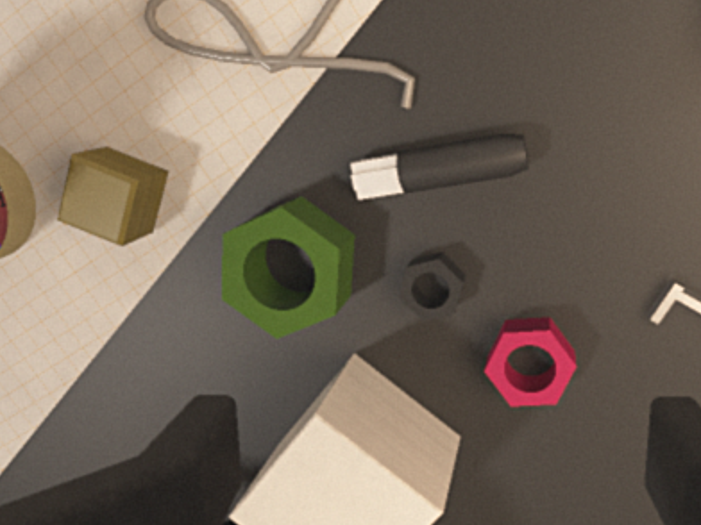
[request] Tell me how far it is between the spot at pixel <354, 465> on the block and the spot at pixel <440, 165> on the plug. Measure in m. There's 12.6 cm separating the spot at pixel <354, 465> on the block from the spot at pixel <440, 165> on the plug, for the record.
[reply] 0.126m
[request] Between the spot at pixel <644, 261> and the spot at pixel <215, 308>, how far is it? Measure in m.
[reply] 0.2m
